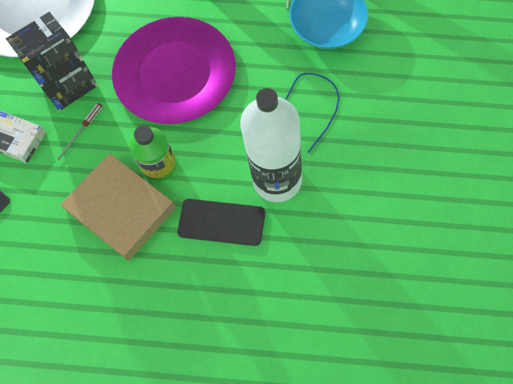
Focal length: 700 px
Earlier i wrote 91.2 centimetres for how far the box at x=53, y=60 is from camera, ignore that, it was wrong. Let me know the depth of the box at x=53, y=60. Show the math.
Real size: about 8.5 cm
Endpoints: (33, 75), (74, 45)
Size in pixels = sqrt((74 - 33)^2 + (75 - 45)^2) = 51 px
Distance = focal length * real size / size in pixels = 700 * 8.5 / 51 = 116.7 cm
